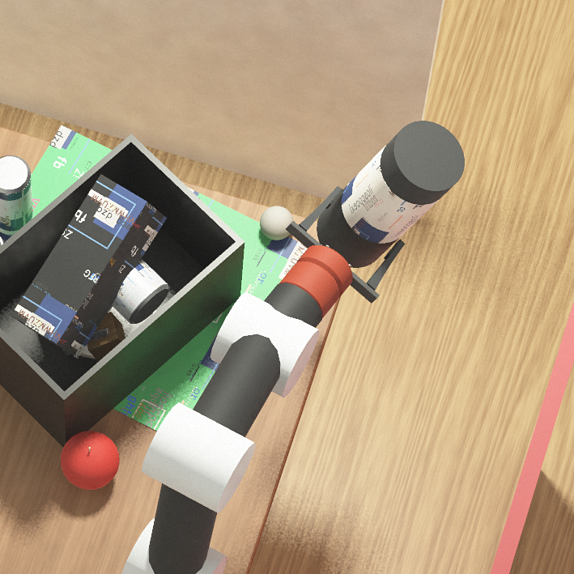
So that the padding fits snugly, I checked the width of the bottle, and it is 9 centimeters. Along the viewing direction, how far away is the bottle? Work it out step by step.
Physical size = 9.0 cm, as given
Endpoints: (364, 167), (417, 220)
Size in the image = √((417 − 364)² + (220 − 167)²) = 75 px
Focal length ≈ 3630 px
Depth = focal length × physical size / size in the image = 3630 × 9.0 / 75 = 435.6 cm
